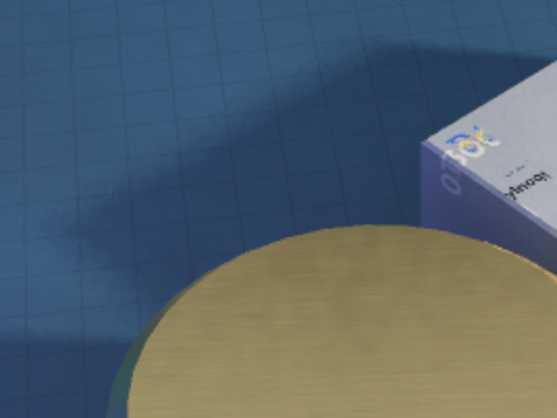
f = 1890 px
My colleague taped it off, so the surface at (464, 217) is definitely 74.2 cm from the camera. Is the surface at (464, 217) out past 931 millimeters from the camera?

no

